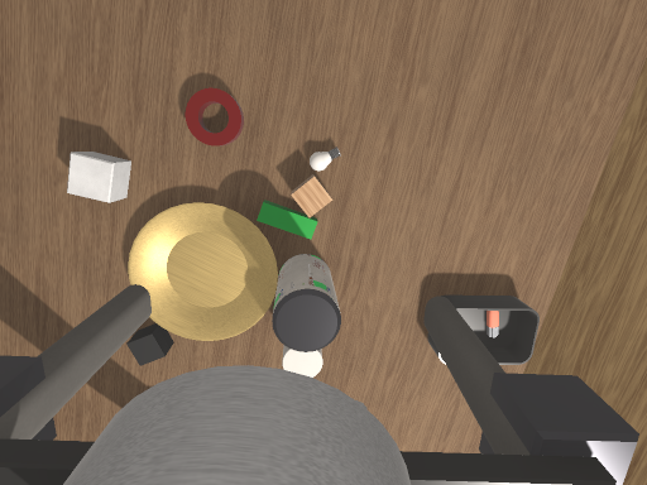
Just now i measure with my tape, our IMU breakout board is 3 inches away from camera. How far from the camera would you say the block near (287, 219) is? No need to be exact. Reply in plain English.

Roughly 17 inches from the viewpoint.

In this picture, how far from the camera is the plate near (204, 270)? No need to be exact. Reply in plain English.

It's 18 inches away.

